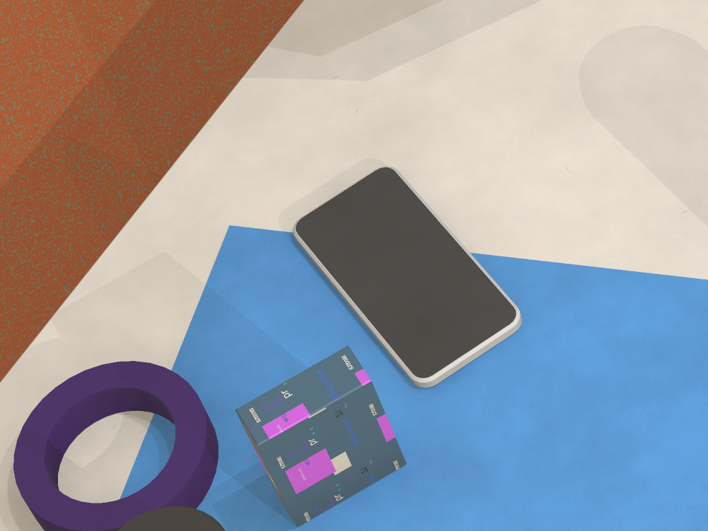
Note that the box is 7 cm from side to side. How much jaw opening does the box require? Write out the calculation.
True size = 7.0 cm (from the question)
So the width is 7.0 cm.
